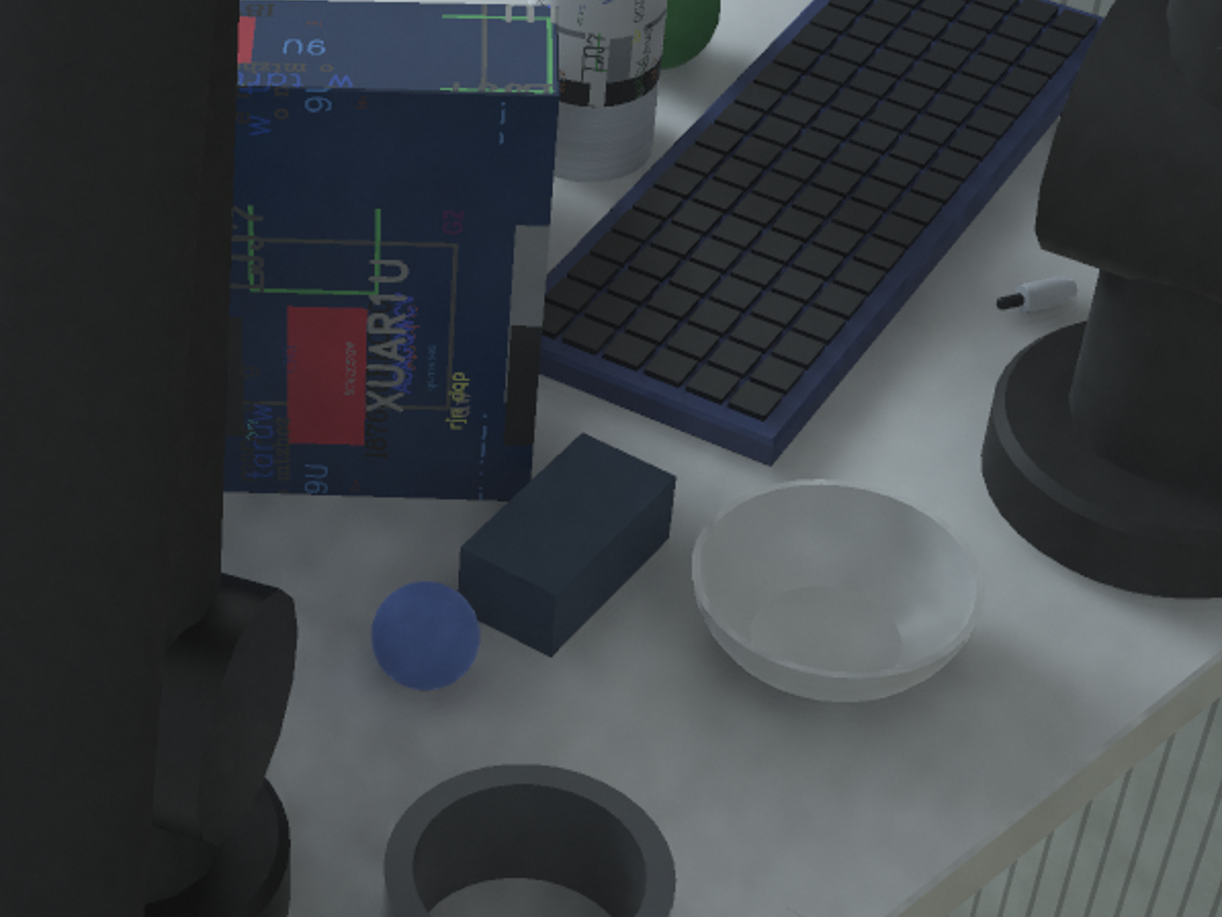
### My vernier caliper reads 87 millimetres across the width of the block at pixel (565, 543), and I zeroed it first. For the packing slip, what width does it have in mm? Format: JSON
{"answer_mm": 87}

